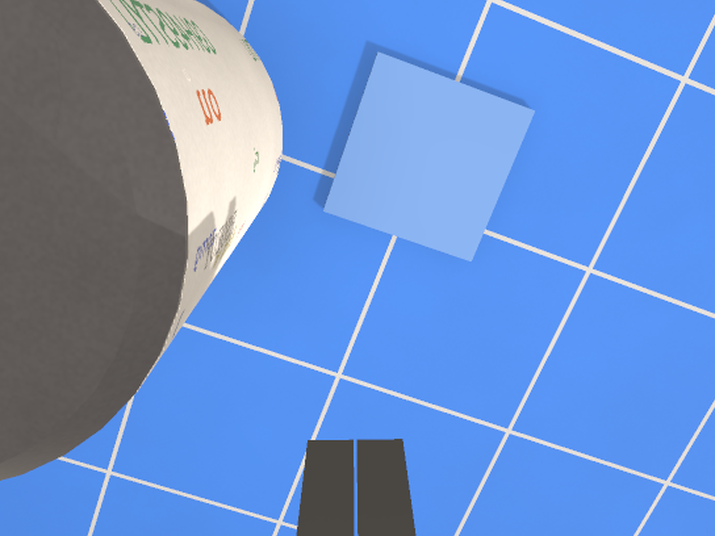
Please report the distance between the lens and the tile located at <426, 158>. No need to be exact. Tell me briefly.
17 cm.
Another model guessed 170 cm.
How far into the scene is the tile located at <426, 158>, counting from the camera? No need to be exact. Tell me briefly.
Around 17 cm.
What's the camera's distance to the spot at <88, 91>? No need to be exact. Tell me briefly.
Maybe 6 cm.
